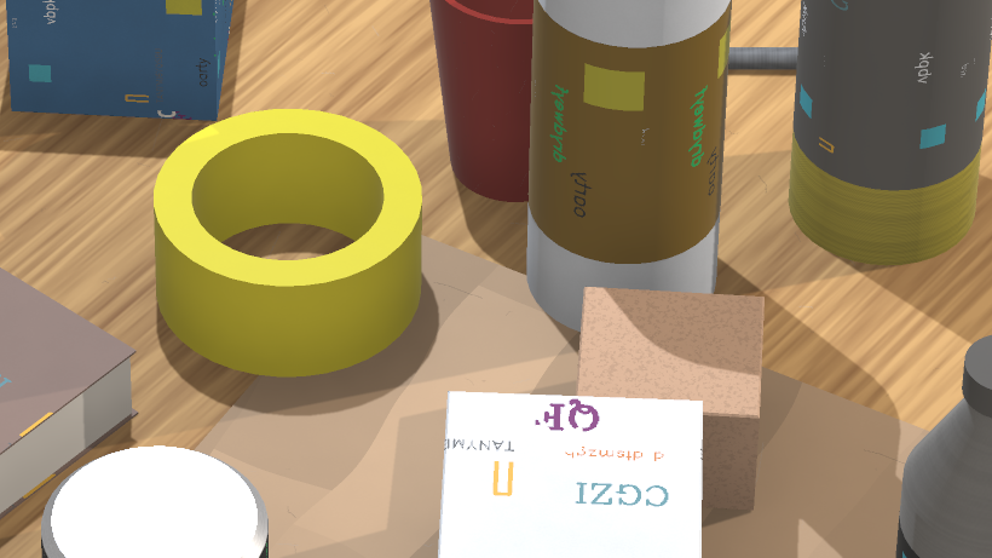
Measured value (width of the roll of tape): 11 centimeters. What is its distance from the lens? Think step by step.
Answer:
Actual span = 11.0 cm, as given
Edges: (155, 242), (421, 242)
Apparent span = 421 − 155 = 266 px
Focal length ≈ 5680 px
Distance from the camera = focal length × actual span / apparent span = 5680 × 11.0 / 266 = 234.9 cm
